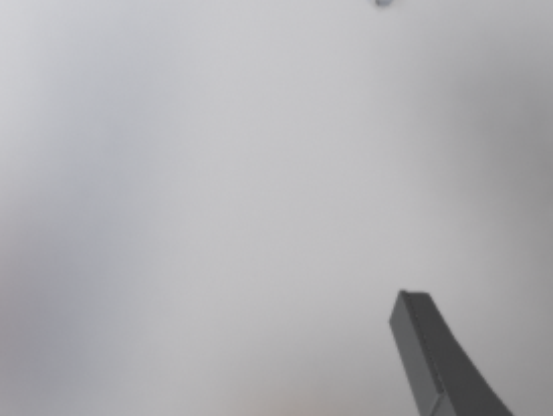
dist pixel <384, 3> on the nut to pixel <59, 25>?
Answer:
0.205 m
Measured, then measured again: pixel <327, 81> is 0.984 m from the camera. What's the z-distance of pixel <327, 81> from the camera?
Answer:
0.984 m
